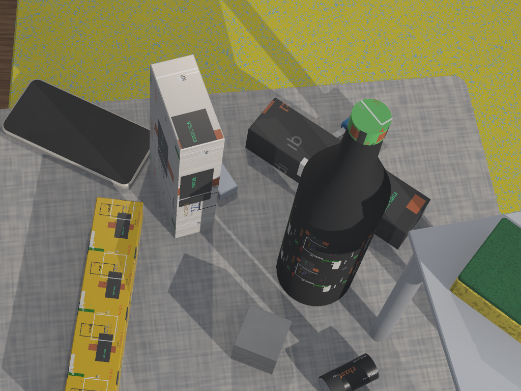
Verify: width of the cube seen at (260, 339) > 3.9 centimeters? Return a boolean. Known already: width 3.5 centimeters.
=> false
